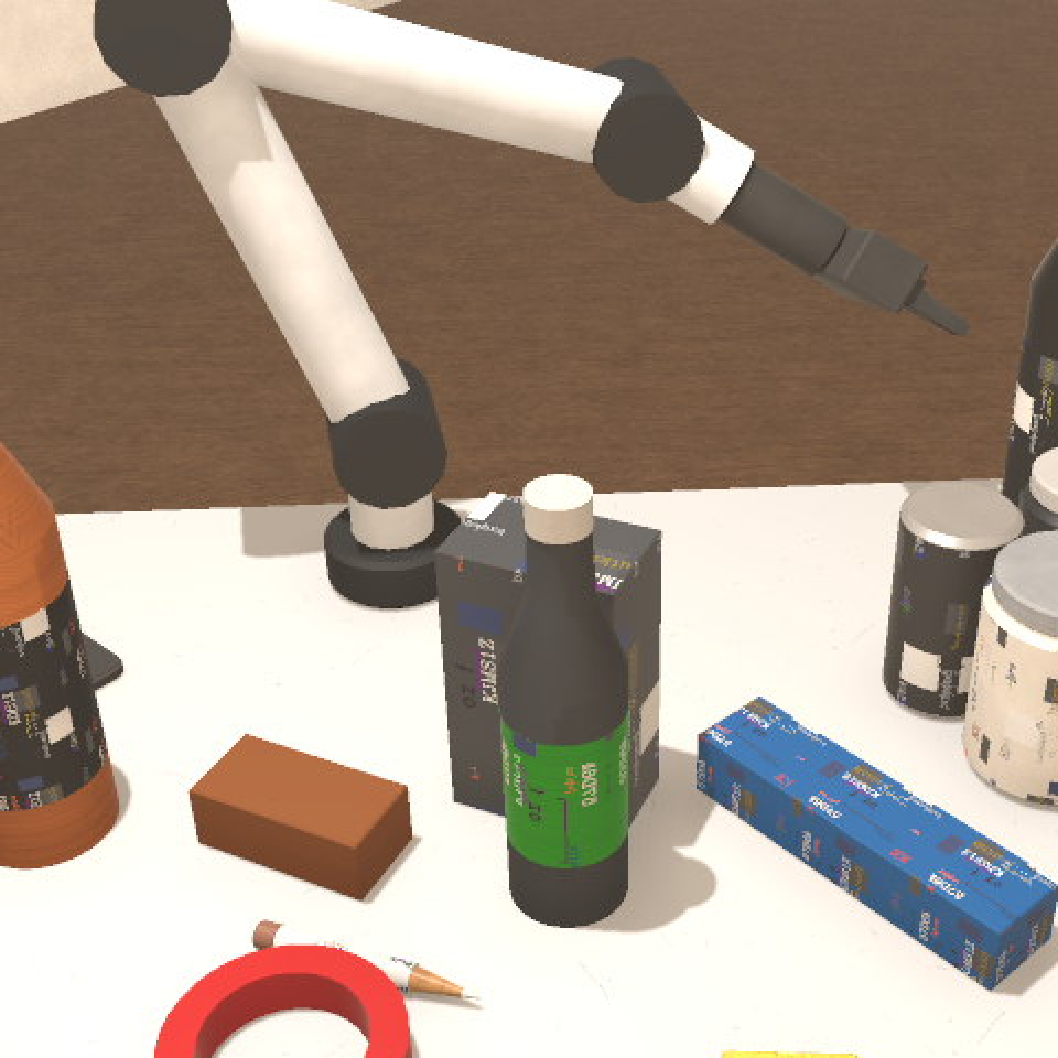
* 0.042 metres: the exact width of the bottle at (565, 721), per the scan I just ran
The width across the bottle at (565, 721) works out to 0.042 metres.
